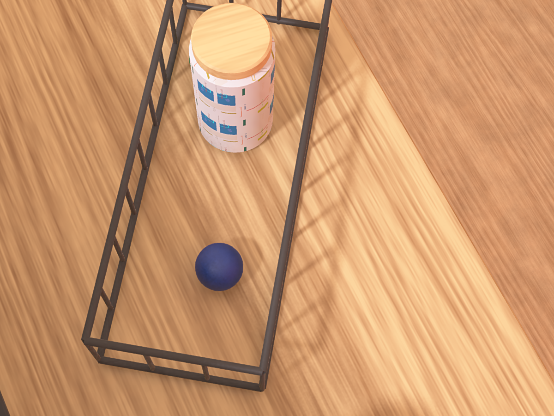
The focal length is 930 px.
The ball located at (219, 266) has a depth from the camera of 32 inches.
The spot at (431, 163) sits 71 inches from the camera.
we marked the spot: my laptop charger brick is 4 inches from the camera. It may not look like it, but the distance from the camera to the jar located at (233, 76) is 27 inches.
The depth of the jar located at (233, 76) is 27 inches.
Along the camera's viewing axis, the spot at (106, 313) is 30 inches out.
